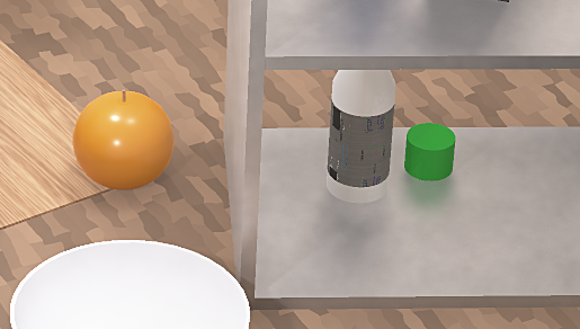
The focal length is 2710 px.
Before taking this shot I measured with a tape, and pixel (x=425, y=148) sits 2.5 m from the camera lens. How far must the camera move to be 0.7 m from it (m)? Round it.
That would be 1.8 m.
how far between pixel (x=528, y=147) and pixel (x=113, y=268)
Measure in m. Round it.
As the crow flies, pixel (x=528, y=147) to pixel (x=113, y=268) is 0.4 m.
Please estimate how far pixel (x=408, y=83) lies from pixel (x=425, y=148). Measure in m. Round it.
The direct distance between pixel (x=408, y=83) and pixel (x=425, y=148) works out to 0.2 m.
